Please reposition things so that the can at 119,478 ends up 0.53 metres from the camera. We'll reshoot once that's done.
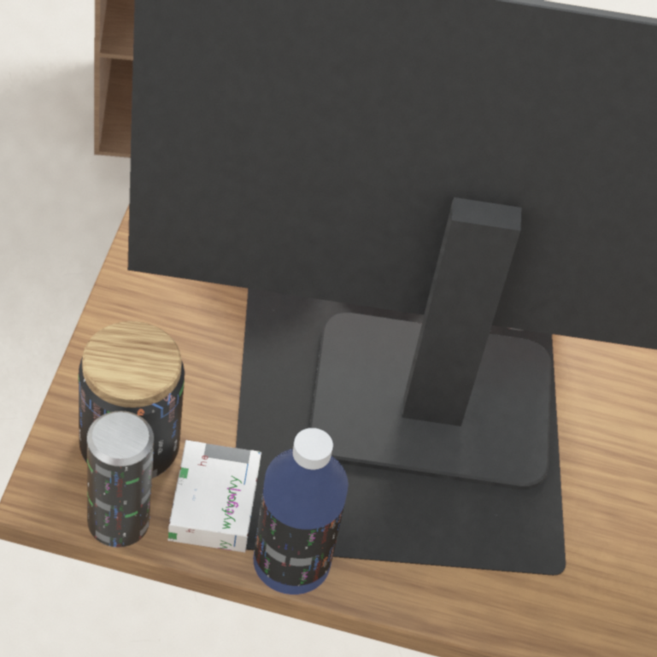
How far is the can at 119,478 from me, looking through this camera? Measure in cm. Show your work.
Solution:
Real size ≈ 5.2 cm
Edges: (87, 479), (151, 479)
Apparent size = 151 - 87 = 64 px
Focal length ≈ 1700 px
Distance = focal length · real size / apparent size = 1700 · 5.2 / 64 = 138.1 cm
